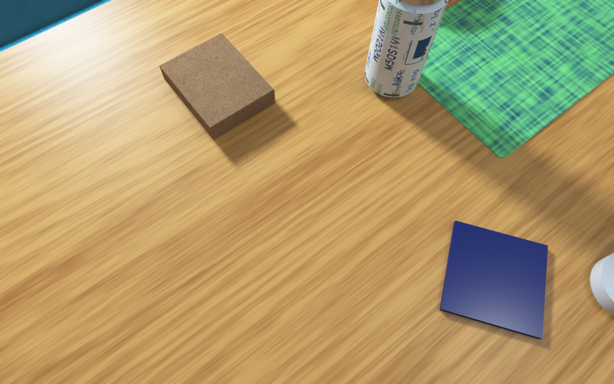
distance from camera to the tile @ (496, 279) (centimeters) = 44.7
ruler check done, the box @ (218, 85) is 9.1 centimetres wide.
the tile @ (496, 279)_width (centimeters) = 9.7
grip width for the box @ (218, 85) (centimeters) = 9.1
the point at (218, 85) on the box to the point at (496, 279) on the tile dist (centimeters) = 36.5
